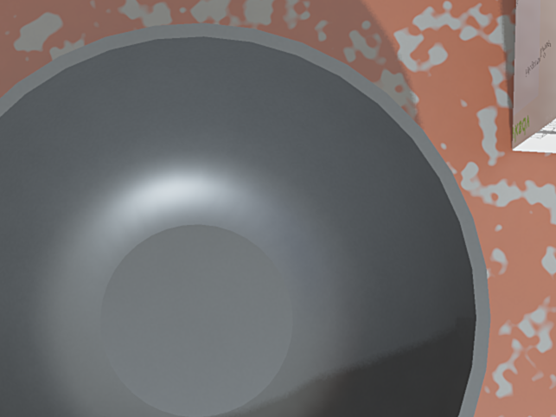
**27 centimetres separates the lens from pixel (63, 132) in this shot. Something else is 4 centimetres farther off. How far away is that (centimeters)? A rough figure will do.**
31

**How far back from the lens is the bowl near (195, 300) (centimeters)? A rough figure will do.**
29

